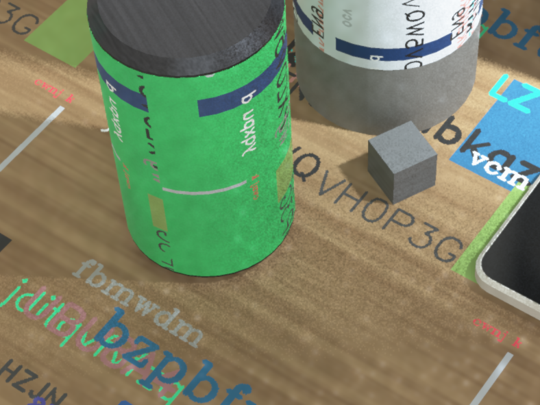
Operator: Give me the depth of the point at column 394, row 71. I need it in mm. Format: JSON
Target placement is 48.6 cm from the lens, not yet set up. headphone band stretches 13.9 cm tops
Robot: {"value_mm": 613}
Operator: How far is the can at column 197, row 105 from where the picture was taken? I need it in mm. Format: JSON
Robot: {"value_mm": 521}
